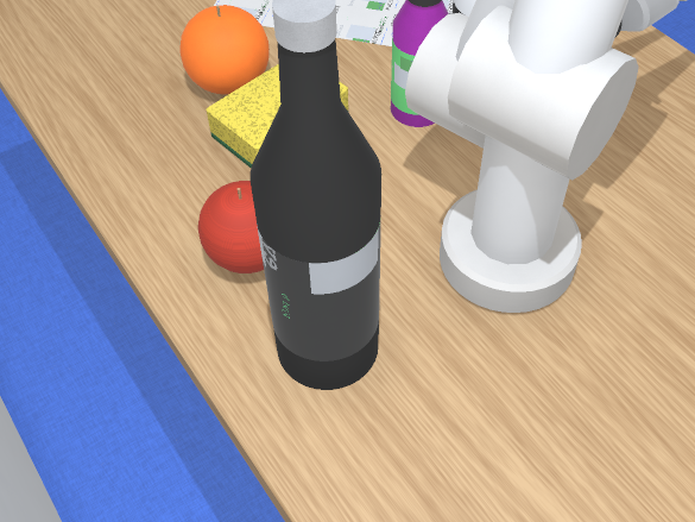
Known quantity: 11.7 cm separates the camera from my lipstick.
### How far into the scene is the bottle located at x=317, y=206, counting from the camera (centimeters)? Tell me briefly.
The bottle located at x=317, y=206 sits about 46.5 cm away.

